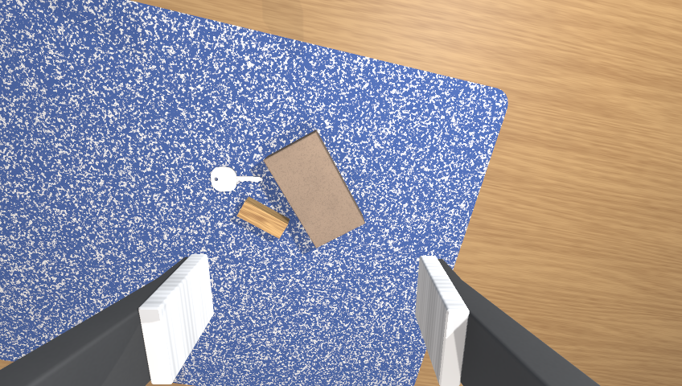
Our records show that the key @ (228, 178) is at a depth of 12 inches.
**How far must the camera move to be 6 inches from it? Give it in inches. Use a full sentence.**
That would be 6 inches.

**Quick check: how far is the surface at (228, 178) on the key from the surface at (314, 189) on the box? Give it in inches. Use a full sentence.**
Measured point to point, the surface at (228, 178) on the key and the surface at (314, 189) on the box are 3.2 inches apart.

